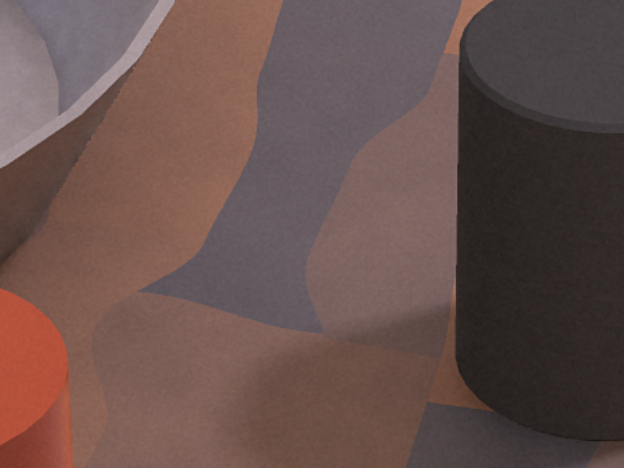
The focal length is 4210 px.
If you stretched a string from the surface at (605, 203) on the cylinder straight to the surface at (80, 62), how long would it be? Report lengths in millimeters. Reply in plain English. Straight line: 153mm.
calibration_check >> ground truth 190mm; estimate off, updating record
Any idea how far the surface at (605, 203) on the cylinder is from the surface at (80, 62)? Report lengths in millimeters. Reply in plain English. That's given as 190mm.
